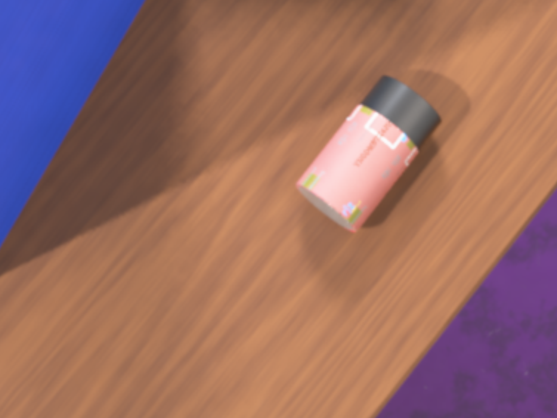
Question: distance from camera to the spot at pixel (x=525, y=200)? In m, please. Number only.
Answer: 0.898

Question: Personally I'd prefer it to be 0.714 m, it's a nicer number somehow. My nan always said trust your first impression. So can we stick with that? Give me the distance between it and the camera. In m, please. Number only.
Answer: 0.898

